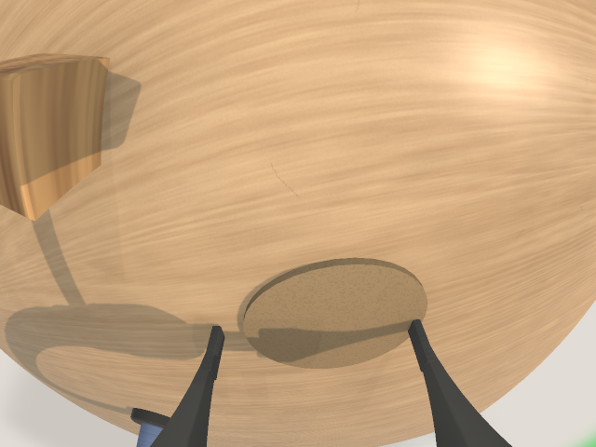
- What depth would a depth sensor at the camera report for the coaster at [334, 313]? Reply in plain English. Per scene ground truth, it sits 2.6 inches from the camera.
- The answer is 2.6 inches.
